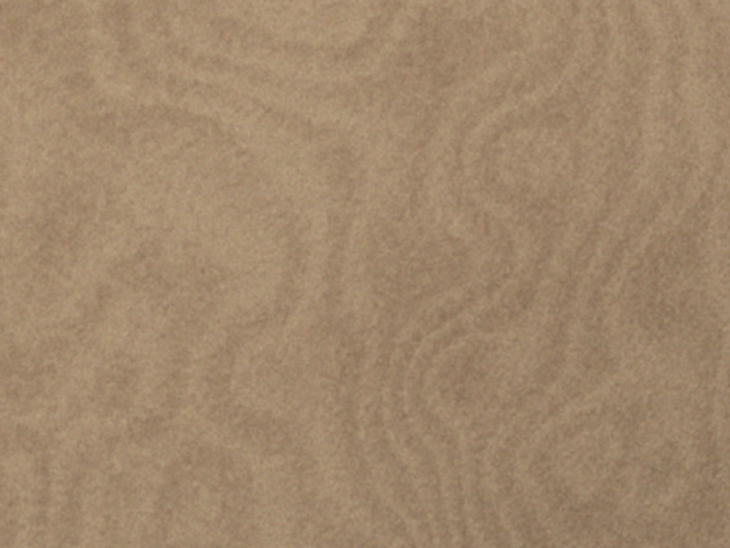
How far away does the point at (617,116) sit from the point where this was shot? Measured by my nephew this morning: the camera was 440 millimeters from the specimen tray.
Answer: approximately 475 millimeters
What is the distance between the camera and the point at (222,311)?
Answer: approximately 439 millimeters
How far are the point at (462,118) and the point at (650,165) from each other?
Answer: approximately 60 millimeters
